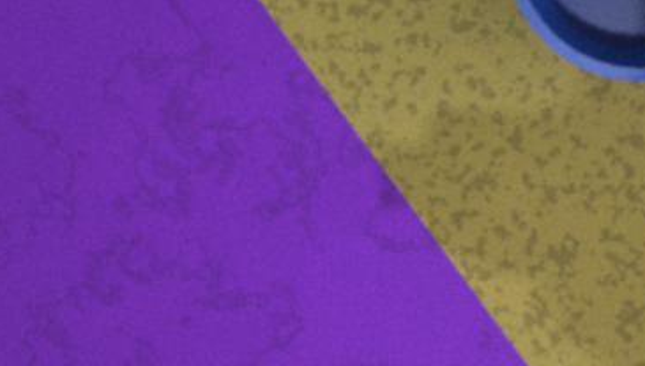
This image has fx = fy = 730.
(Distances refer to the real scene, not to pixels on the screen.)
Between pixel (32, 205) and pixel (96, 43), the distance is 86 millimeters.
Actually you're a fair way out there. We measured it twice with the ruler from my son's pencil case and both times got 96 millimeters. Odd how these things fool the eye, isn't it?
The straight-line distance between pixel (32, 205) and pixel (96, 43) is 96 millimeters.
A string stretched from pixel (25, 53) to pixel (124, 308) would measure 135 millimeters.
